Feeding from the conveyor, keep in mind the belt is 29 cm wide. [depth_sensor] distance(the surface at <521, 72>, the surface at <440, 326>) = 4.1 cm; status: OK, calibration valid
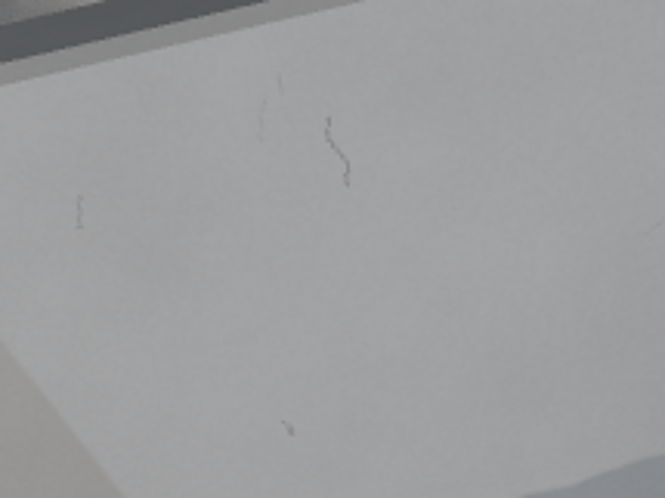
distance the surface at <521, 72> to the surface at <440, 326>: 4.1 cm.
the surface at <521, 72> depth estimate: 16.3 cm.
